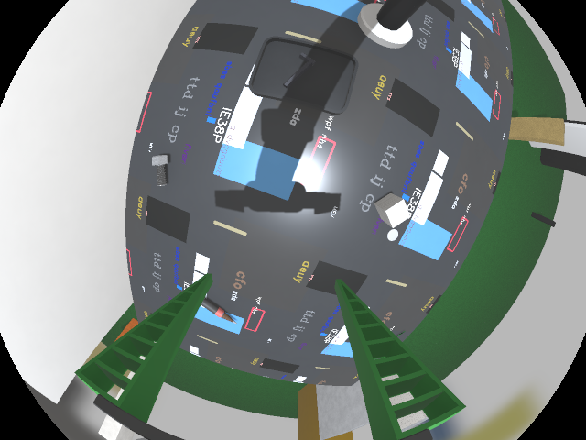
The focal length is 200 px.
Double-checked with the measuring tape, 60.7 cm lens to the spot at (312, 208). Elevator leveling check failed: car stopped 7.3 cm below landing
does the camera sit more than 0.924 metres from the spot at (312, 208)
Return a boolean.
false
